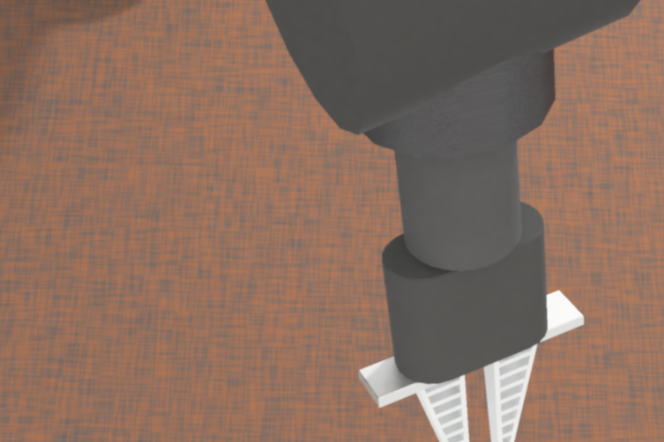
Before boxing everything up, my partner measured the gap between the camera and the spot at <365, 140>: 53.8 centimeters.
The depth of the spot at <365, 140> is 53.8 centimeters.
